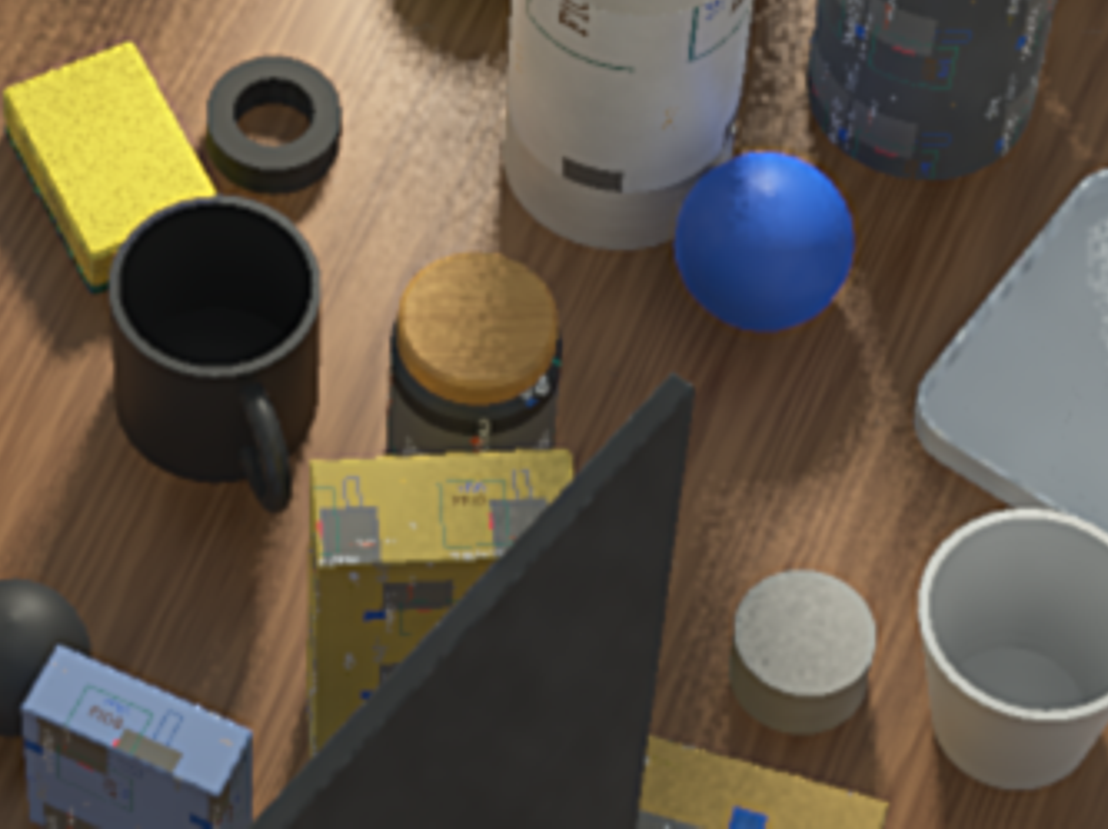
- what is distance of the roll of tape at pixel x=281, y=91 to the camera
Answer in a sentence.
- The camera sees the roll of tape at pixel x=281, y=91 at a depth of 204 cm.
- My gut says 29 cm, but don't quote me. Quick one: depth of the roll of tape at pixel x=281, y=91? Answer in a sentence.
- Along the camera's viewing axis, the roll of tape at pixel x=281, y=91 is 204 cm out.
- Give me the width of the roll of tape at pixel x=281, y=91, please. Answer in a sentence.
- The width of the roll of tape at pixel x=281, y=91 is 5 cm.
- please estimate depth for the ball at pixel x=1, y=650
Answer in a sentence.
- The ball at pixel x=1, y=650 is at a depth of 186 cm.
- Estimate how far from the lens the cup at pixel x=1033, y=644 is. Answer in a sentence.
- The camera is separated from the cup at pixel x=1033, y=644 by 190 cm.
